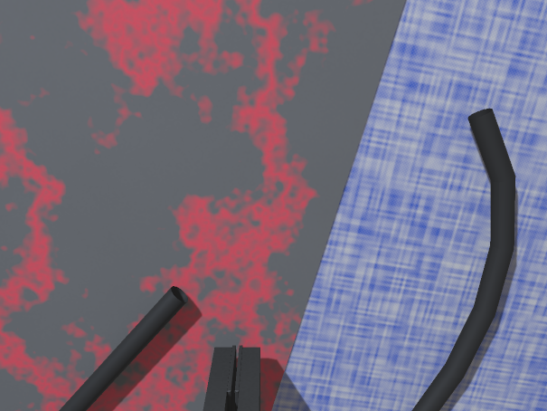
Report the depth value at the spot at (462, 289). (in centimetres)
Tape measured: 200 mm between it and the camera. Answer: 20 centimeters.
